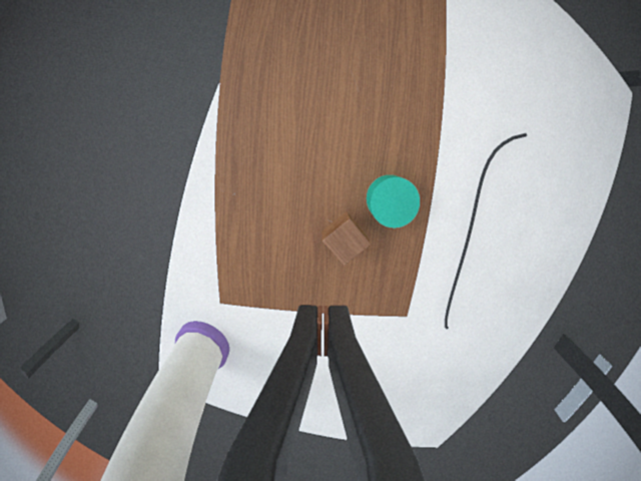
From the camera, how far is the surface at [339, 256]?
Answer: 32.1 cm.
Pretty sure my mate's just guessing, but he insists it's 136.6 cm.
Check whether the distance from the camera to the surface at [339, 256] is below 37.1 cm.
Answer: Yes.
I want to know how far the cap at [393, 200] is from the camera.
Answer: 30.9 cm from the camera.
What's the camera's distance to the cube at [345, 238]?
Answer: That's 31.4 cm.
